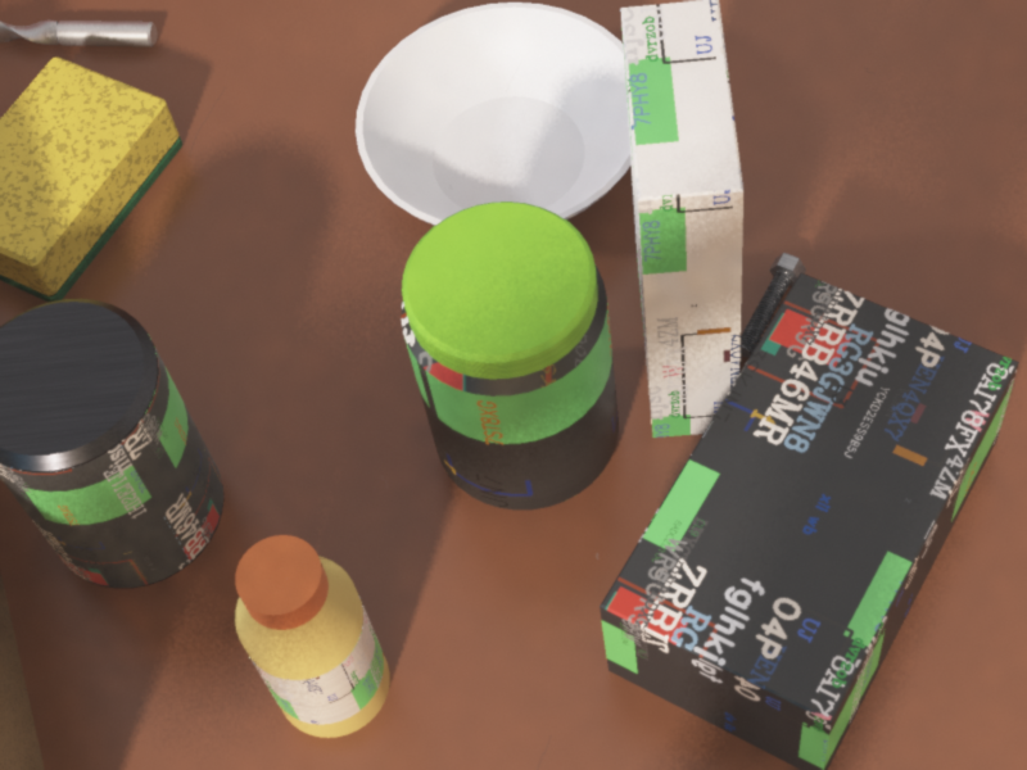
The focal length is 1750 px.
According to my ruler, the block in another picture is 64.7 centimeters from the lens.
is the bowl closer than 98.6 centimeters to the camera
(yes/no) yes
